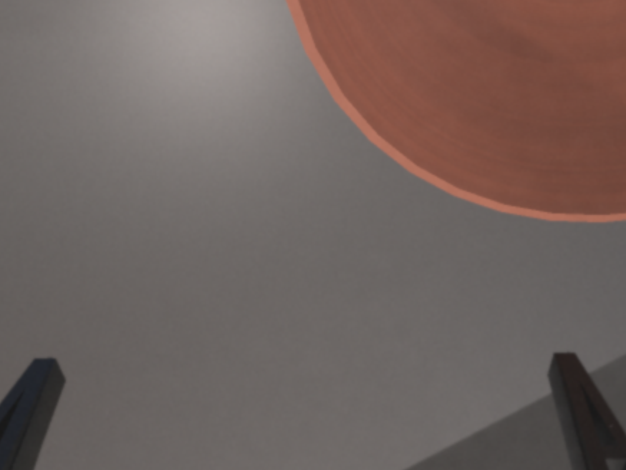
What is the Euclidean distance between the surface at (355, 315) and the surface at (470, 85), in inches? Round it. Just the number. 7
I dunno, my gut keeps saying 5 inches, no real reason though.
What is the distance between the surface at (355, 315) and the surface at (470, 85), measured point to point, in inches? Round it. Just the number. 7
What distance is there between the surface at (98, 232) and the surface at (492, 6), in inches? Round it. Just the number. 8
